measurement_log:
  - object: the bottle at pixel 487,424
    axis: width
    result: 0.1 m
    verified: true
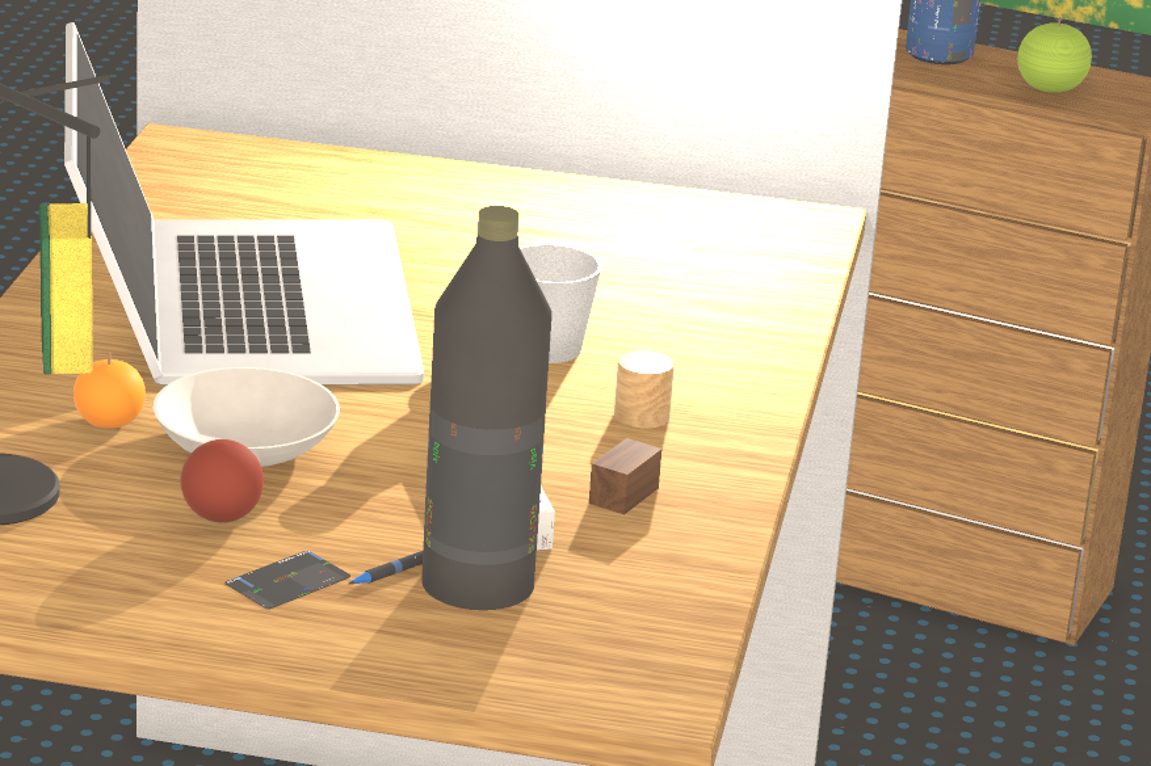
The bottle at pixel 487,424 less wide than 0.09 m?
No
